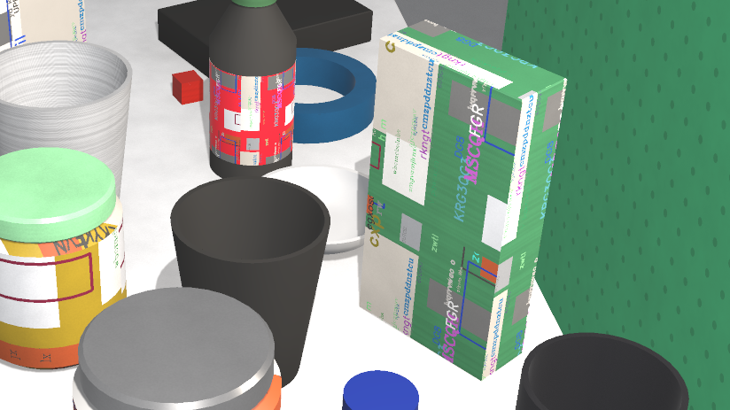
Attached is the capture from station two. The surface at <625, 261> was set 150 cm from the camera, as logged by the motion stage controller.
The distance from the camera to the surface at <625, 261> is 150 cm.
